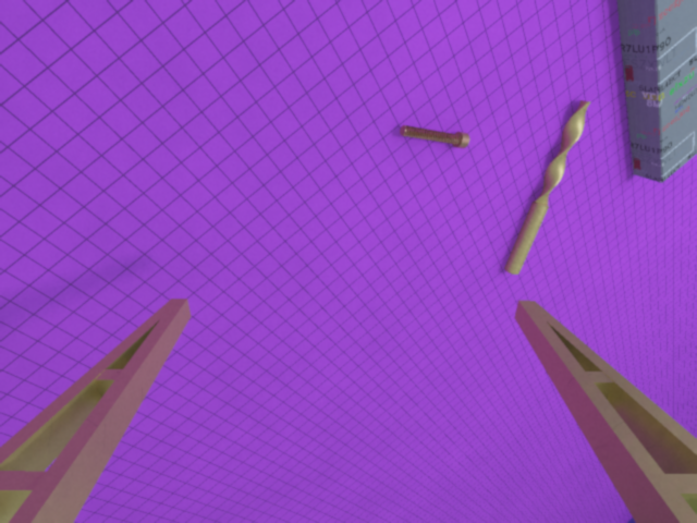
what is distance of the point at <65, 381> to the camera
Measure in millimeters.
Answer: 214mm
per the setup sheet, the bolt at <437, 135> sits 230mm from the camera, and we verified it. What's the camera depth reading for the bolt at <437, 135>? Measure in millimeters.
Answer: 230mm
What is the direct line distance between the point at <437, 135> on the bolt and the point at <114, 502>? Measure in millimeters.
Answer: 314mm
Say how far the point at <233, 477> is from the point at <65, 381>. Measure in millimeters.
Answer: 150mm
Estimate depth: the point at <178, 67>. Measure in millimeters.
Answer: 171mm
